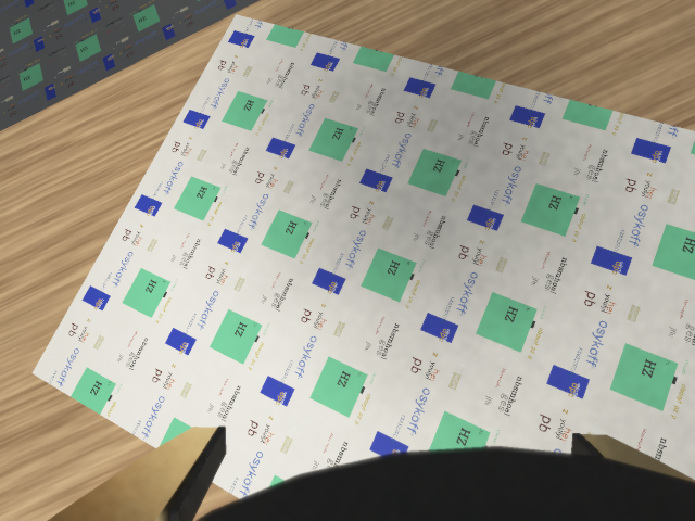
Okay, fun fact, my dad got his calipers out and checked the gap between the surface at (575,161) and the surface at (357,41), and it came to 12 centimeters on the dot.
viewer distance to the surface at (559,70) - 22.2 centimeters
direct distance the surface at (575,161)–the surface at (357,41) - 12 centimeters
